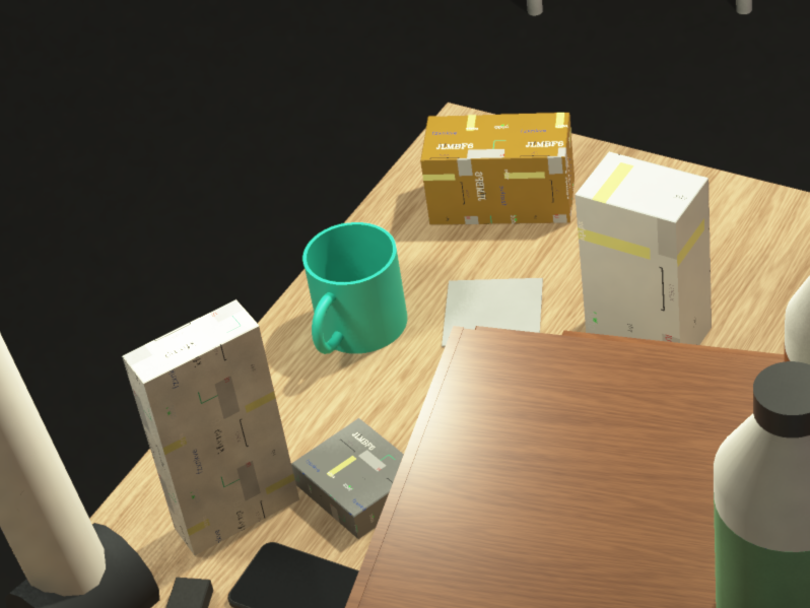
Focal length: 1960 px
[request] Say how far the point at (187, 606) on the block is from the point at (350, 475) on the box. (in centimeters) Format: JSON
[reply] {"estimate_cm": 17}
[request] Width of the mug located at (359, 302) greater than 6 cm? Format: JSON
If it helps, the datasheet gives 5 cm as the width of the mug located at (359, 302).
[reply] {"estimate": false}
